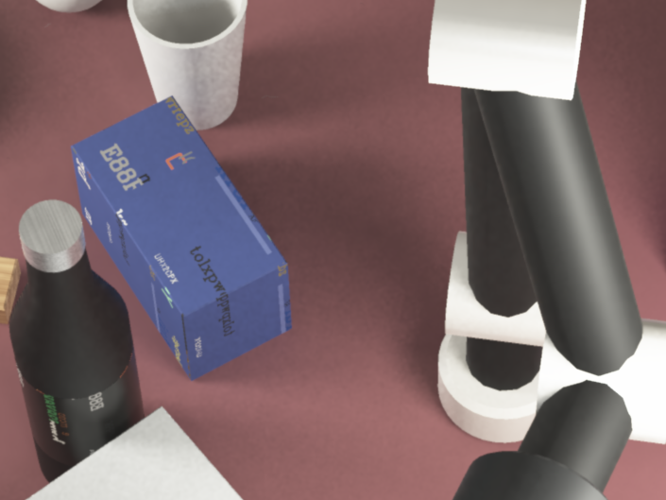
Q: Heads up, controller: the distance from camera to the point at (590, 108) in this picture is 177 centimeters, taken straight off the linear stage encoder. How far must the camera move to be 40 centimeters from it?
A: 137 centimeters
